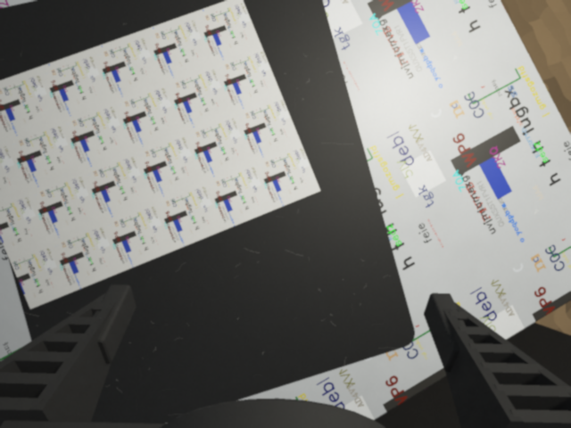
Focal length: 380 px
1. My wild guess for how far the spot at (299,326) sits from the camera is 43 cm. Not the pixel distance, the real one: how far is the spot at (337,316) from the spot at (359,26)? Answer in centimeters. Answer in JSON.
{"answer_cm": 29.5}
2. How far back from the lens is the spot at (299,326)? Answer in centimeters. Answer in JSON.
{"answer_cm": 37.5}
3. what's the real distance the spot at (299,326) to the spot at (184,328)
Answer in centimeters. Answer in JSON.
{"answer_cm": 11.2}
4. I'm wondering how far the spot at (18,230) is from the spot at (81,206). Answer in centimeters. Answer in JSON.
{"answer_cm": 6.1}
